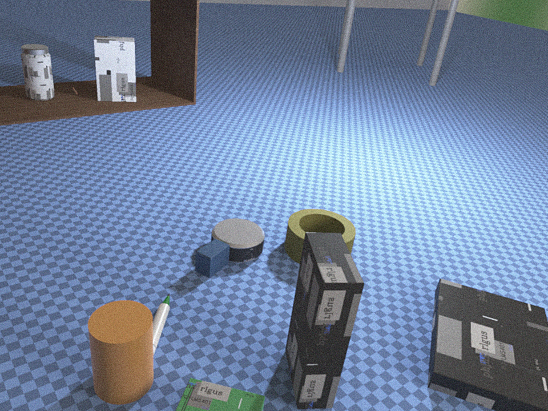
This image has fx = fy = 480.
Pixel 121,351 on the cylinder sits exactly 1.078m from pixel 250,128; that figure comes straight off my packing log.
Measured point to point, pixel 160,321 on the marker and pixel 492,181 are 1.084m apart.
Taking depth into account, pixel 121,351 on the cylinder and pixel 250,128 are 1.078m apart.
